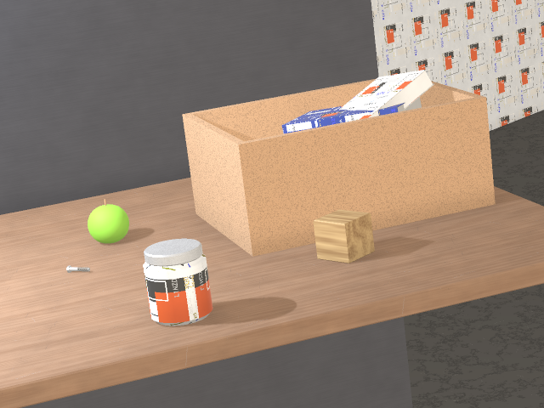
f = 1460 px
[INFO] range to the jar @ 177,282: 1.9 meters
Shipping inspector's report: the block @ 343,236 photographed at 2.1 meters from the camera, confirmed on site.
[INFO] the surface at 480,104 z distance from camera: 2.3 meters
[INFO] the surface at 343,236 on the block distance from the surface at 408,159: 0.2 meters
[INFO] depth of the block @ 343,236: 2.1 meters
